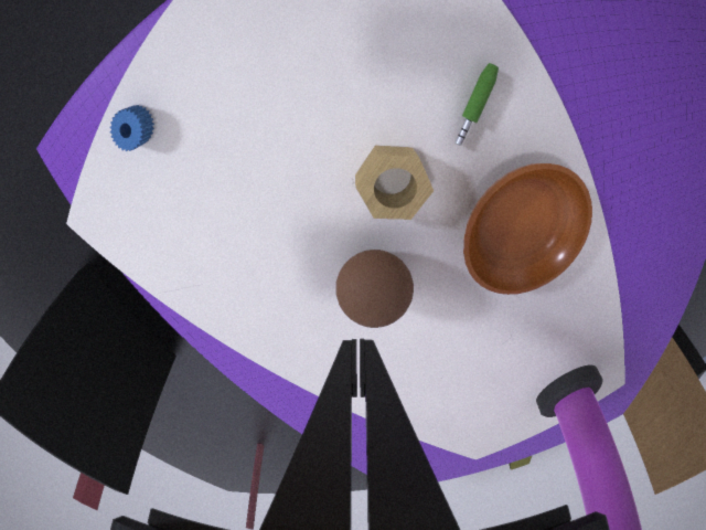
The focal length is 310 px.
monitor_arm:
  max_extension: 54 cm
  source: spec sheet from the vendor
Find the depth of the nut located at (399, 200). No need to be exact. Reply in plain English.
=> About 15 cm.
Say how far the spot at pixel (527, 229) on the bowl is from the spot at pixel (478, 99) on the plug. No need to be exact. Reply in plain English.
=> My estimate is 9 cm.
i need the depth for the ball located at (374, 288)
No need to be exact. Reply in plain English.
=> 15 cm or so.
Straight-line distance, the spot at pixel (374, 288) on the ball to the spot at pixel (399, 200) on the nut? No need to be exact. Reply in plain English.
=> About 5 cm, straight-line.
